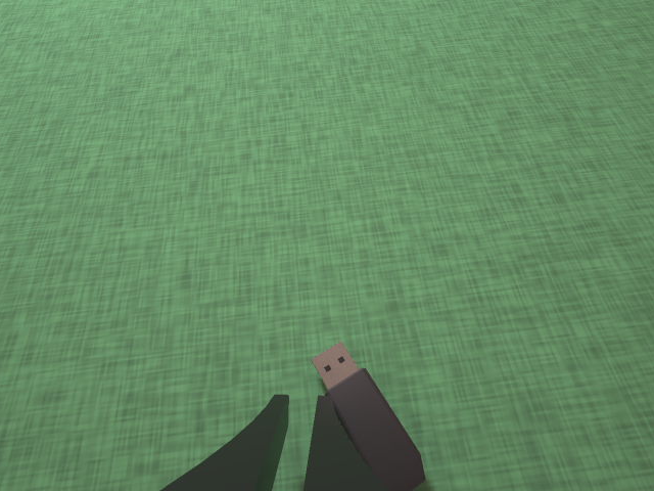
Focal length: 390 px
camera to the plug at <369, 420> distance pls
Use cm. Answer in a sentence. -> The camera sees the plug at <369, 420> at a depth of 11.7cm.
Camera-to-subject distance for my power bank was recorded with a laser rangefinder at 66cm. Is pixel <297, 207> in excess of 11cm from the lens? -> yes
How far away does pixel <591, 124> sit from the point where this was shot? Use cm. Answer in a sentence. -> The range from the camera to pixel <591, 124> is 18.8cm.
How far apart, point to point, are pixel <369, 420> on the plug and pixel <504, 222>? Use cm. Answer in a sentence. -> The 3D distance between pixel <369, 420> on the plug and pixel <504, 222> comes to 9.9cm.
